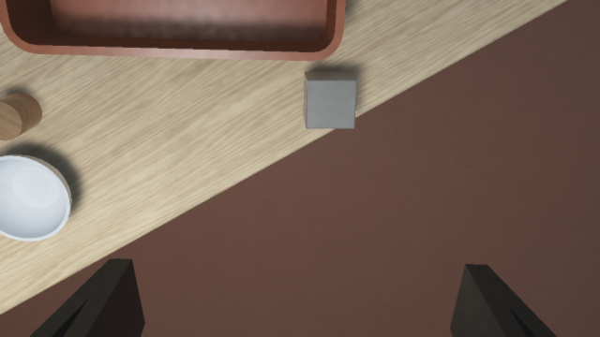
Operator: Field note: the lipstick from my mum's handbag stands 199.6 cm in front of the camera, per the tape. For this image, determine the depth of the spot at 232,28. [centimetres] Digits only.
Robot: 38.9
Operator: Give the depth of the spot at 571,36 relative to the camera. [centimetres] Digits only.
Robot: 111.8
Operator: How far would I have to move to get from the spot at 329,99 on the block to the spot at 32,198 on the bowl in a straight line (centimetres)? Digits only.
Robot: 29.7
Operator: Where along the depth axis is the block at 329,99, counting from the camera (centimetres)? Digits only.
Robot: 37.7
